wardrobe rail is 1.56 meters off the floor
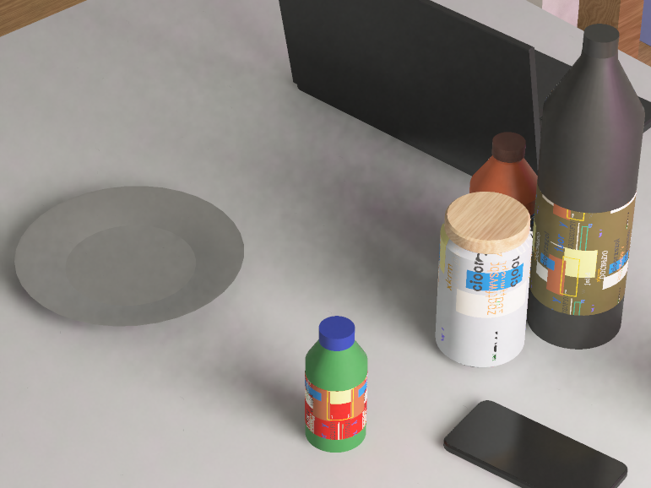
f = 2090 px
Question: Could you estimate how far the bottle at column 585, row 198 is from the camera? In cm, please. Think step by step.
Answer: Physical span: about 8.7 cm
Endpoints: (537, 181), (636, 190)
Apparent span = sqrt((636 - 537)^2 + (190 - 181)^2) = 99 px
Distance from the camera = focal length * physical span / apparent span = 2090 * 8.7 / 99 = 183.7 cm
